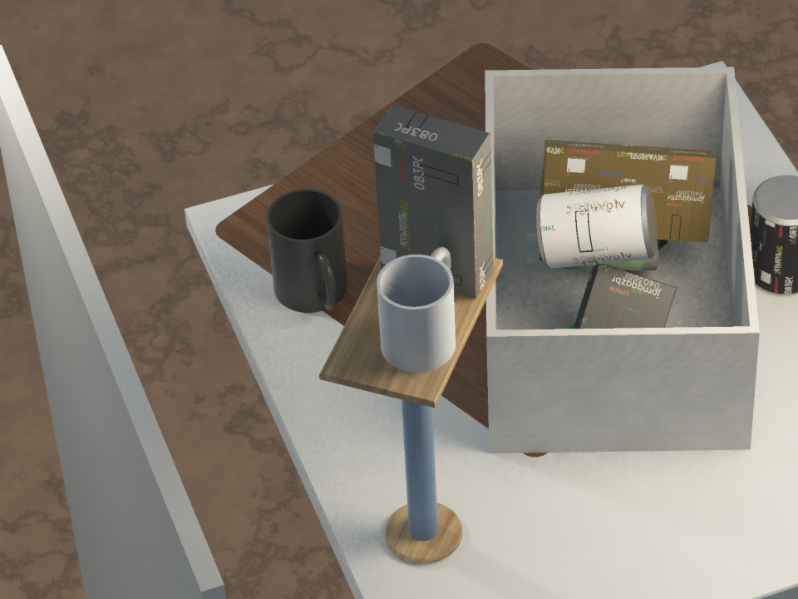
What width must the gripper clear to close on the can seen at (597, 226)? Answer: ~0.07 m
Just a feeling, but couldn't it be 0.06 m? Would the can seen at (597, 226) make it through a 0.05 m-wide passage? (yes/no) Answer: No
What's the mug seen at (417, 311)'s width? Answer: ~0.06 m
